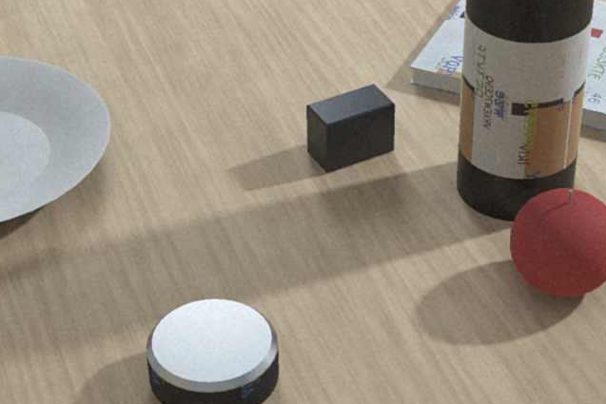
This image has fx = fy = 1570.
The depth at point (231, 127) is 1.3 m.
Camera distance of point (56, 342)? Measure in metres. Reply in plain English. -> The distance from the camera to point (56, 342) is 1.1 m.
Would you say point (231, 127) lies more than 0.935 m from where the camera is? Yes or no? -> Yes.
